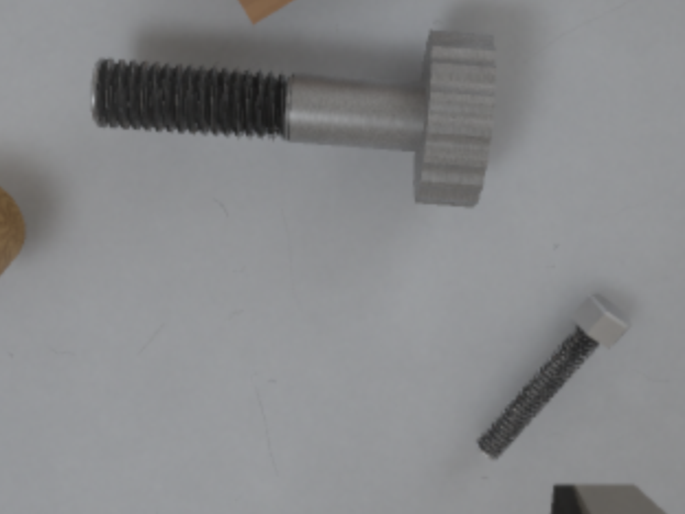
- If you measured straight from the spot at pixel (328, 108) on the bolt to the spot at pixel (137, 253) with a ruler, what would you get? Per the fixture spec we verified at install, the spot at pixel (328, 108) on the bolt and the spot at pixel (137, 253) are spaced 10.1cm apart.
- 10.1cm.
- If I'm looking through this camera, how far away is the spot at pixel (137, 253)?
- 37.2cm.
